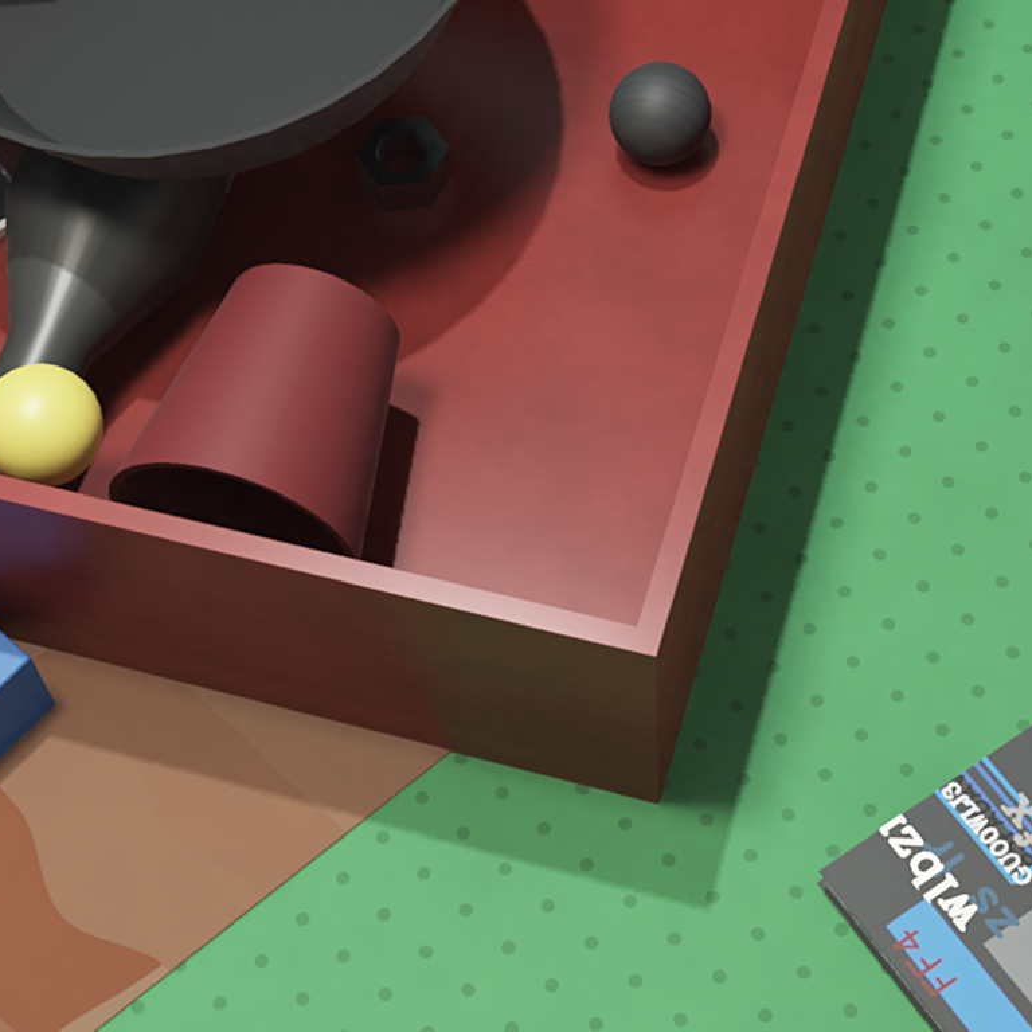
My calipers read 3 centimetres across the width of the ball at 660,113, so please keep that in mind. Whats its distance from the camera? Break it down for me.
Physical span = 3.0 cm (as stated)
Endpoints: (609, 113), (710, 113)
Span in the image = 710 − 609 = 101 px
Focal length ≈ 2490 px
Depth = focal length × physical span ÷ span in the image = 2490 × 3.0 ÷ 101 = 74.0 cm
